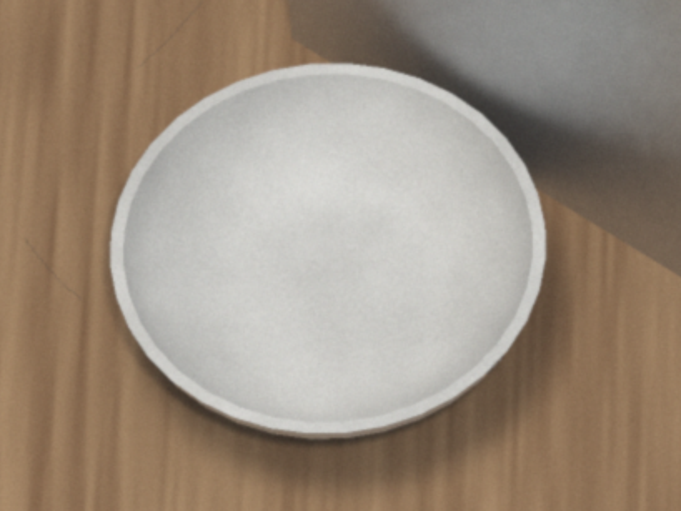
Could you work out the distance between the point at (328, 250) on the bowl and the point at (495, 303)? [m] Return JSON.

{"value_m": 0.05}

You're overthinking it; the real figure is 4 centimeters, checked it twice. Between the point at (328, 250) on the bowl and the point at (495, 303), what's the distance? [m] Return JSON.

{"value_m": 0.04}

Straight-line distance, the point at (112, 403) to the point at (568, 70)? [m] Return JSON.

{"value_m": 0.12}

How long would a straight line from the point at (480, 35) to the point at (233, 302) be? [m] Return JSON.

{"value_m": 0.08}

